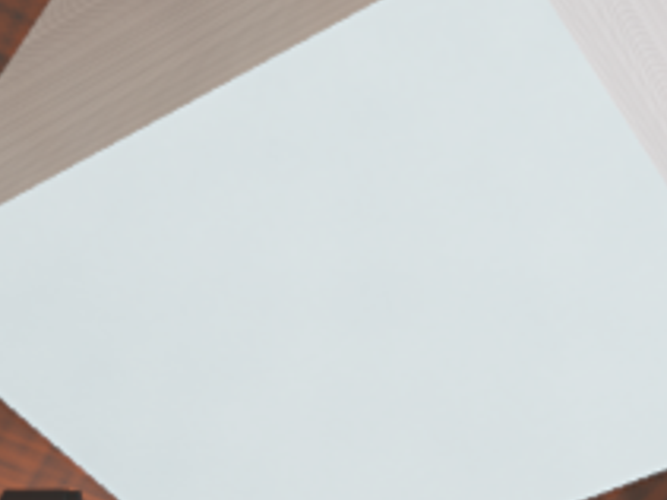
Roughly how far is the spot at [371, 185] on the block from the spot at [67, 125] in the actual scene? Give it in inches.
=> That's roughly 0.9 inches.
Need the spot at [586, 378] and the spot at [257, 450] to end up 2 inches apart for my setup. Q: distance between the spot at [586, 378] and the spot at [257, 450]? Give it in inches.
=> It's about 1.1 inches.
